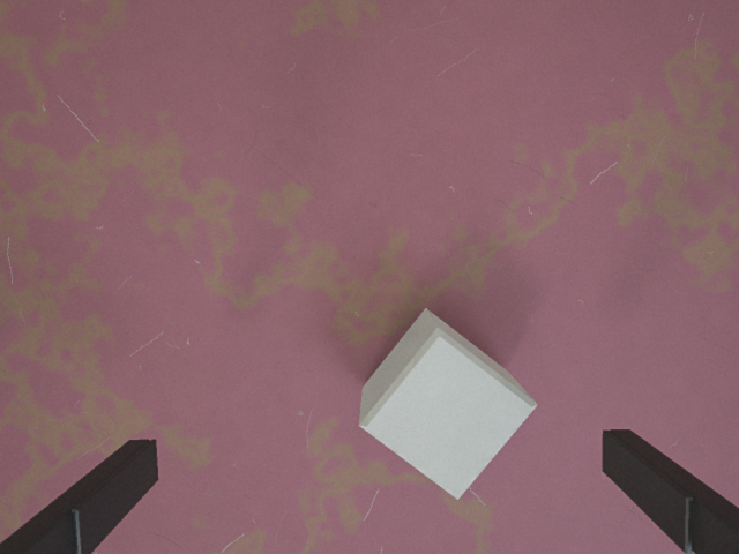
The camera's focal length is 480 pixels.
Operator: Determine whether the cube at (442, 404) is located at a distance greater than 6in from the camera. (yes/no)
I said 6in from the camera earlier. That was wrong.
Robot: No
